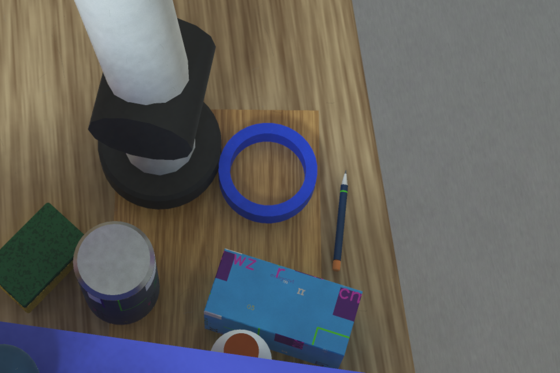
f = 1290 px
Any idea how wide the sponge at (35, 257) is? About 63 mm.
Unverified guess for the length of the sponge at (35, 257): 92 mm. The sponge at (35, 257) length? About 91 mm.
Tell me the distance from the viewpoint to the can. About 1161 mm.
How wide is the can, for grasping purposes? About 71 mm.
